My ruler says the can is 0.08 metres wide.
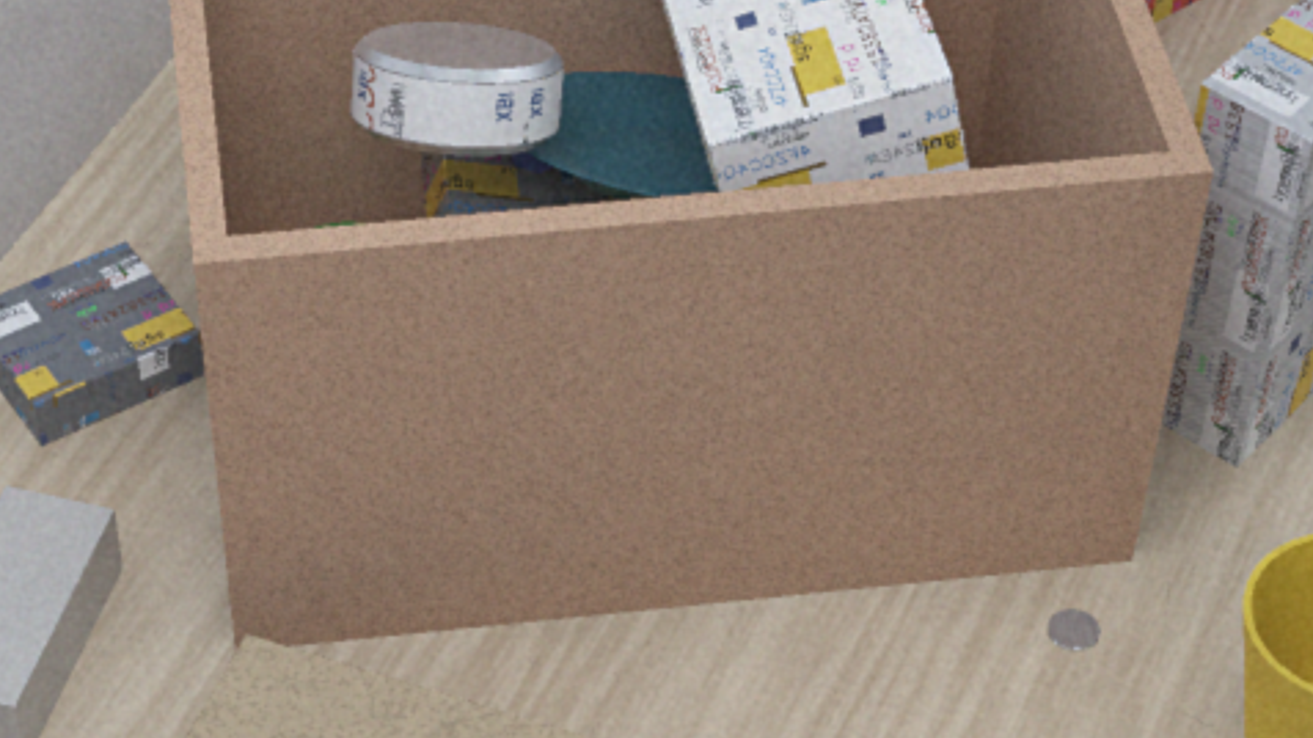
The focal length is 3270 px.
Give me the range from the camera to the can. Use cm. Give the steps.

Real span = 8.0 cm, as given
Edge pixels: (352, 81), (561, 95)
Span in the image = √((561 − 352)² + (95 − 81)²) = 209 px
Depth = focal length × real span / span in the image = 3270 × 8.0 / 209 = 125.2 cm
